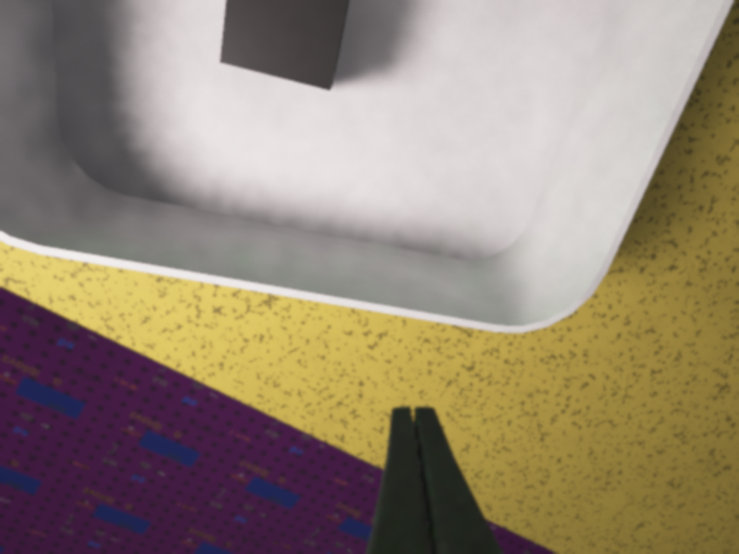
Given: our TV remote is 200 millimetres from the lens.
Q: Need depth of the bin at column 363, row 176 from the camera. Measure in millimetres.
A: That's 219 millimetres.
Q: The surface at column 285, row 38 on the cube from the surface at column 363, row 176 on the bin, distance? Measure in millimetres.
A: I'd say 74 millimetres.
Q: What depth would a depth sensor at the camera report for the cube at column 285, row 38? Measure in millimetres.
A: 158 millimetres from the camera.
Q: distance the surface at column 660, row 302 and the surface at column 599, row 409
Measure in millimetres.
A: It's about 78 millimetres.
